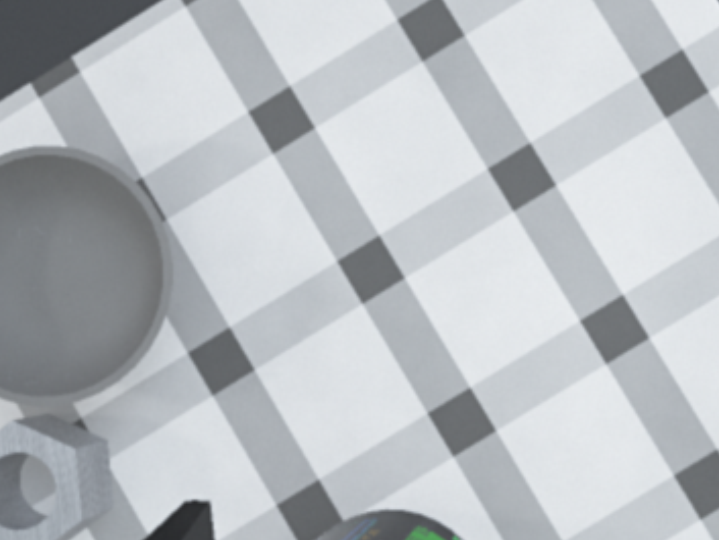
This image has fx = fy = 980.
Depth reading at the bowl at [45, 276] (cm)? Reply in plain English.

The depth of the bowl at [45, 276] is 35.1 cm.

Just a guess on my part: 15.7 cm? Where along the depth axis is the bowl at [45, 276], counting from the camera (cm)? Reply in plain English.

The bowl at [45, 276] has a depth from the camera of 35.1 cm.

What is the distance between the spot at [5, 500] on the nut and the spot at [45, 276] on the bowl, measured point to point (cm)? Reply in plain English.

The 3D distance between the spot at [5, 500] on the nut and the spot at [45, 276] on the bowl comes to 7.3 cm.

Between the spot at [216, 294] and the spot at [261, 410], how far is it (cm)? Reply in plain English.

The 3D distance between the spot at [261, 410] and the spot at [216, 294] comes to 4.1 cm.

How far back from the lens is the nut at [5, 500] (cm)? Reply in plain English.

In camera coordinates, the nut at [5, 500] has a depth of 34.5 cm.

